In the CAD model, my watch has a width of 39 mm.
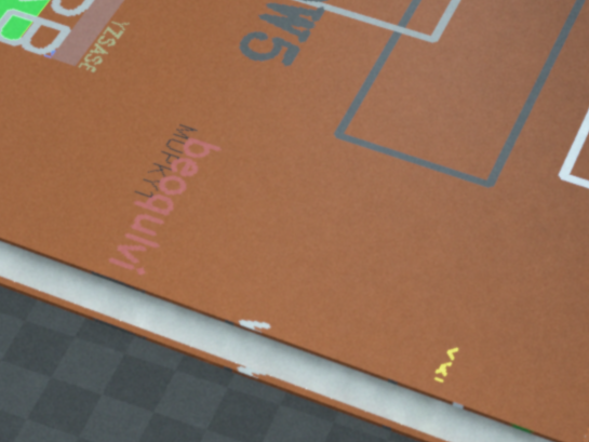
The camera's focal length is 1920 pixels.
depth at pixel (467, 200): 358 mm.
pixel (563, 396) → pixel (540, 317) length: 17 mm.
